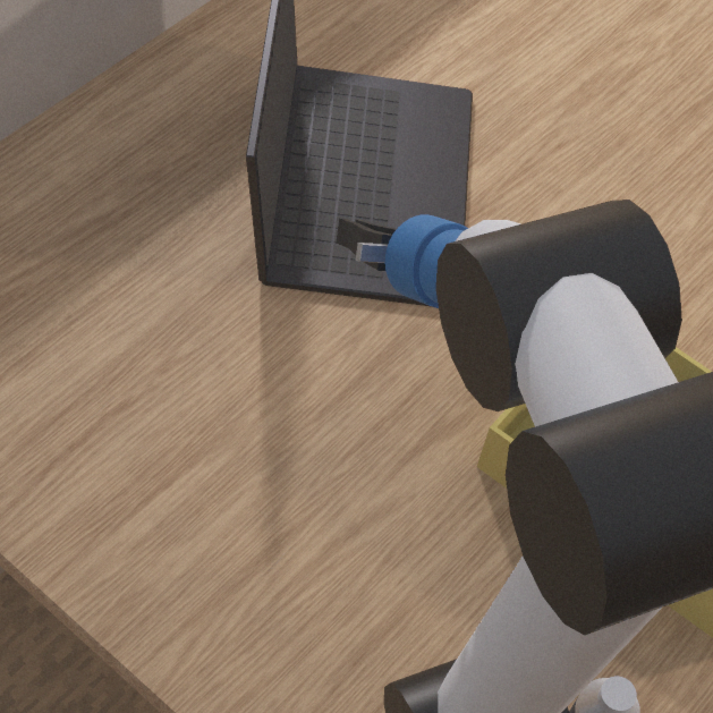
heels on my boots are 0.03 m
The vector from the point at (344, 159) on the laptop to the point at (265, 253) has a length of 0.18 m.
